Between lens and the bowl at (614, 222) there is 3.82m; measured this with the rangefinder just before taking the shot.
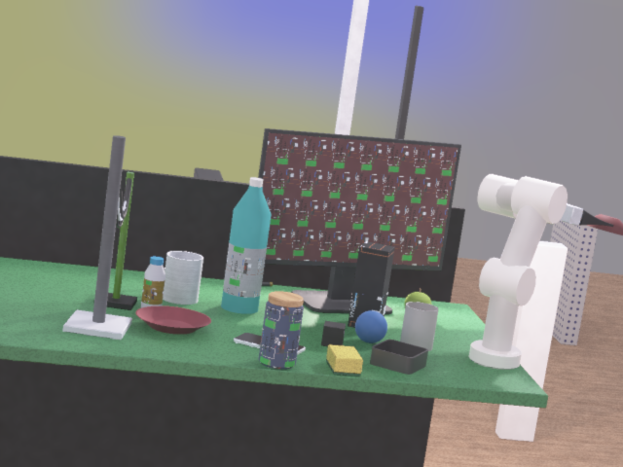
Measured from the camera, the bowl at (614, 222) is 3.82m away.
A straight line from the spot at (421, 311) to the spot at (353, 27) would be 3.68m long.
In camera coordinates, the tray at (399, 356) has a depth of 3.34m.
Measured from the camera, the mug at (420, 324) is 3.53m away.
